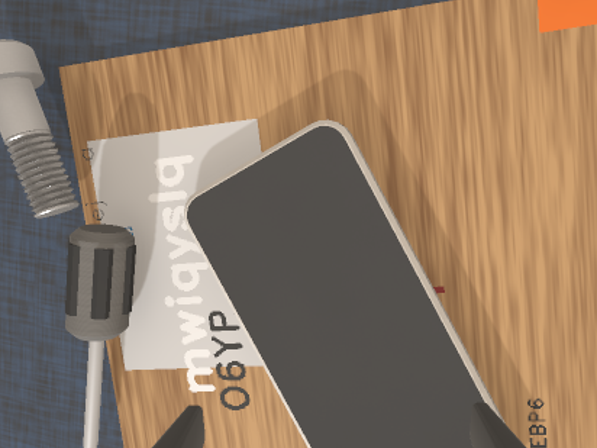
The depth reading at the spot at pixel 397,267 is 17.2 cm.
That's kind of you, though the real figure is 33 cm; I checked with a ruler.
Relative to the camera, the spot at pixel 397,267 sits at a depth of 33 cm.
